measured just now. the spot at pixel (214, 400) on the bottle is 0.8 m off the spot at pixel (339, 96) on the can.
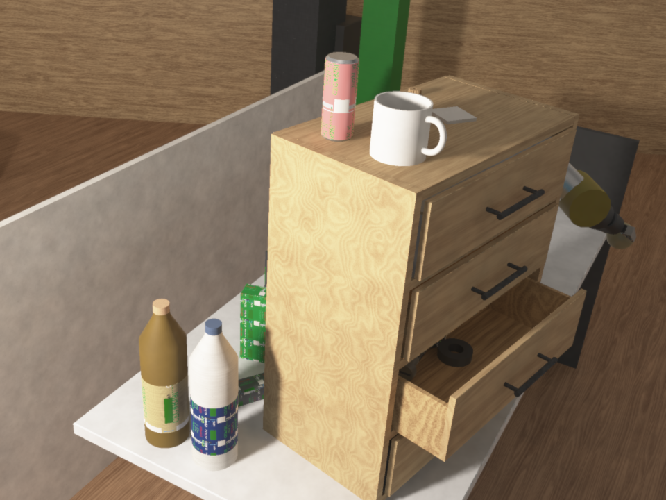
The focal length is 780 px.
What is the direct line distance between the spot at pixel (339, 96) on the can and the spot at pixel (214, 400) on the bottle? 0.8 m
